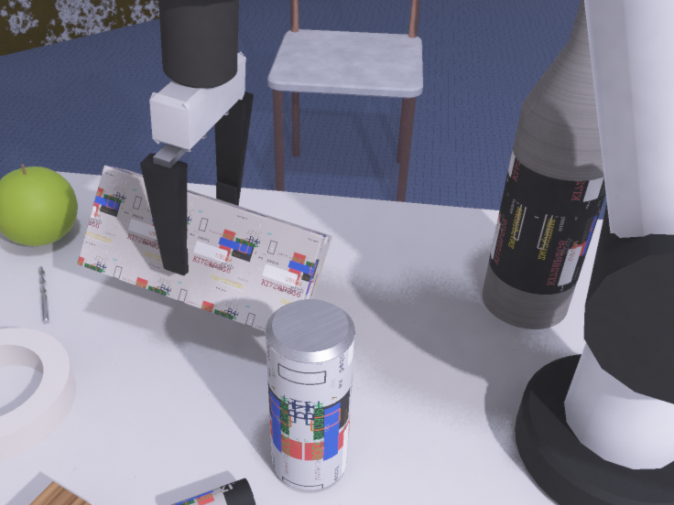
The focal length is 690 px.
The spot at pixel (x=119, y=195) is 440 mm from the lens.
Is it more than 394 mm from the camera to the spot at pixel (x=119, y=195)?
yes
